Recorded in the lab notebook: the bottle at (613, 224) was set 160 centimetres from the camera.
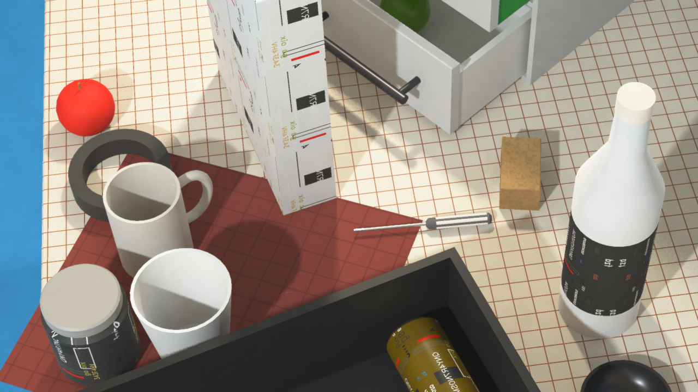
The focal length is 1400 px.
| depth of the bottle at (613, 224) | 160 centimetres. |
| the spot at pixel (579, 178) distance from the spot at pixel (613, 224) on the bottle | 7 centimetres. |
